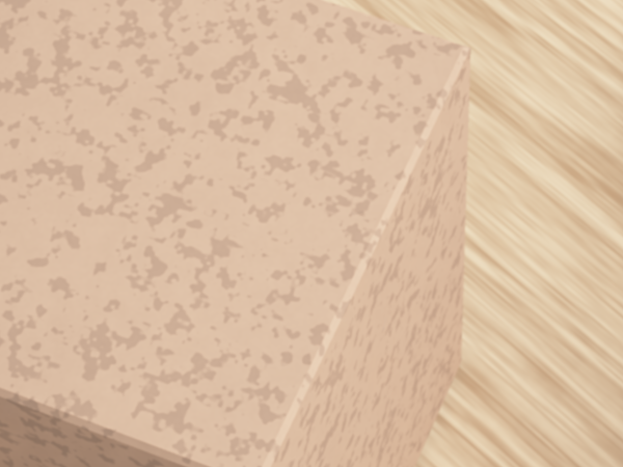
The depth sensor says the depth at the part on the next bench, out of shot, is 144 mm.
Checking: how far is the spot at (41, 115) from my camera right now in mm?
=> 286 mm
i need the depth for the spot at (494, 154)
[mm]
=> 393 mm
